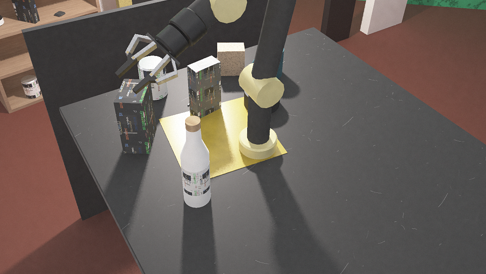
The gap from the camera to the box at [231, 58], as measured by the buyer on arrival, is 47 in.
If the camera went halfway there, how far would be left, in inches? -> 23.5 in
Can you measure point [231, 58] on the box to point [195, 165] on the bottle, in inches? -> 17.8 in
